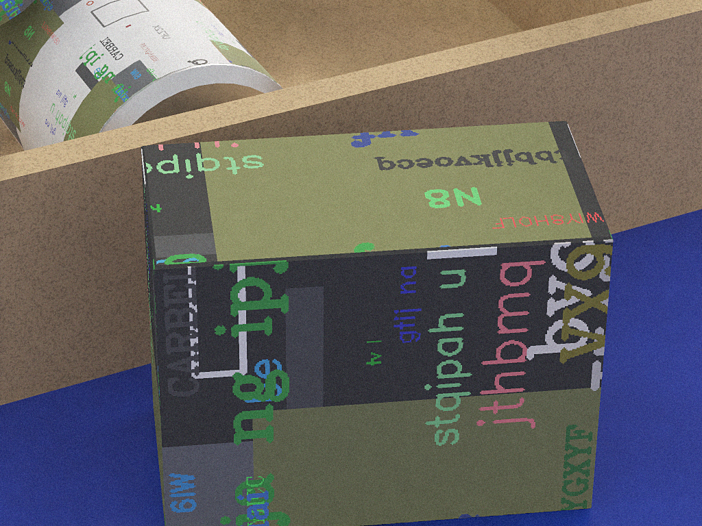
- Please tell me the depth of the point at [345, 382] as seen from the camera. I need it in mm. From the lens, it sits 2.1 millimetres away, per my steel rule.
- It looks closer to 631 millimetres, so I'd double-check that 2.1 millimetres.
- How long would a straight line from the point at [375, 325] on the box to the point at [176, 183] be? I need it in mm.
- Approximately 65 millimetres.
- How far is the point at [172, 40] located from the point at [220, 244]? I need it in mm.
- Approximately 131 millimetres.
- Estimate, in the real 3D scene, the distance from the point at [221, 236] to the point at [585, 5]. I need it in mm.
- Approximately 265 millimetres.
